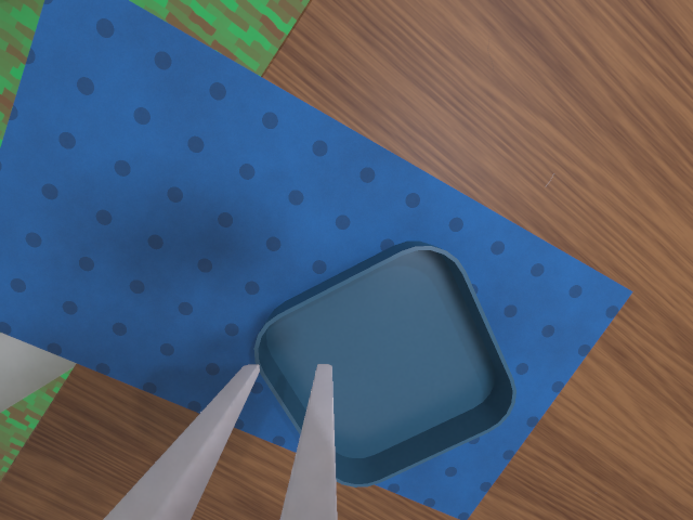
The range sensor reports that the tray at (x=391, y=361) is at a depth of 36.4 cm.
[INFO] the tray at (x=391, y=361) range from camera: 36.4 cm
